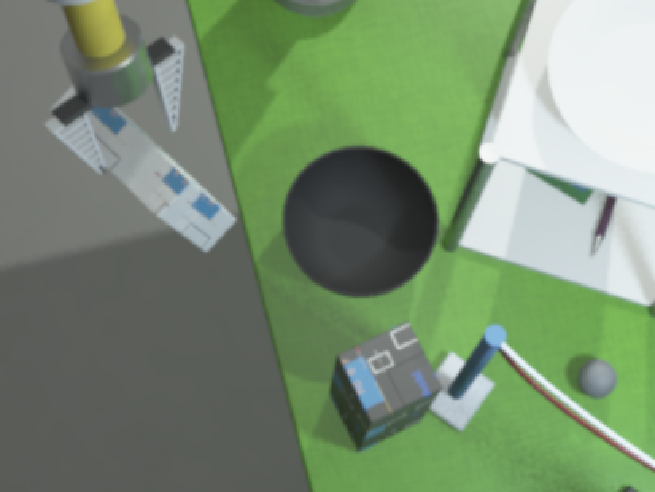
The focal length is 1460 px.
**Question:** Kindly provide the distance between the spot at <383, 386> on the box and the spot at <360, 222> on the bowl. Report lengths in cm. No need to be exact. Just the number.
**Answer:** 28

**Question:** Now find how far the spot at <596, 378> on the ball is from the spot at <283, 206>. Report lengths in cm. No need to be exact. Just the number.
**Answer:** 35

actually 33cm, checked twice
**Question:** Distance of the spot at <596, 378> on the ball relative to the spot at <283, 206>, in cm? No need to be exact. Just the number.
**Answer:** 33

